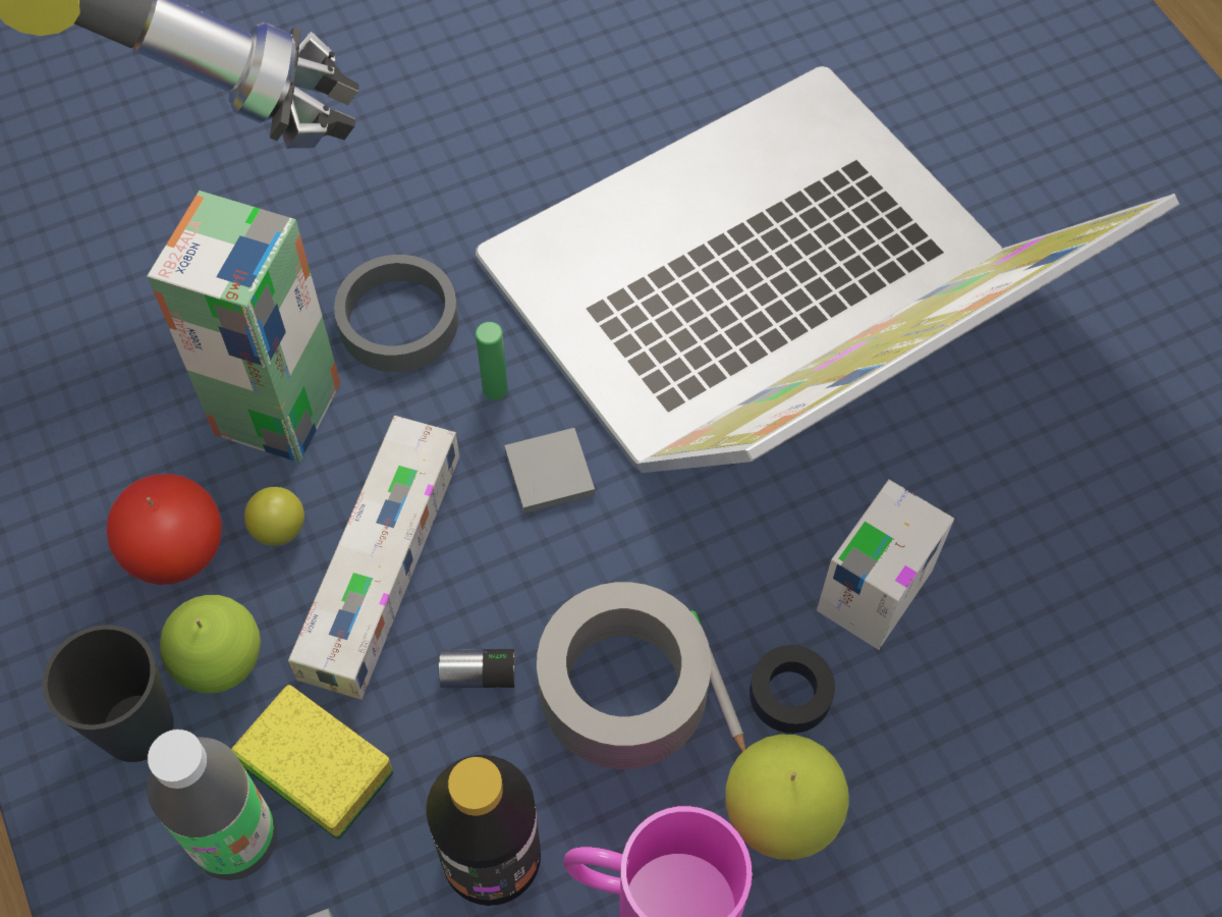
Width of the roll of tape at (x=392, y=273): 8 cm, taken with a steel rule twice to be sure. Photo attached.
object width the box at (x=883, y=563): 5 cm.
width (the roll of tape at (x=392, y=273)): 8 cm.
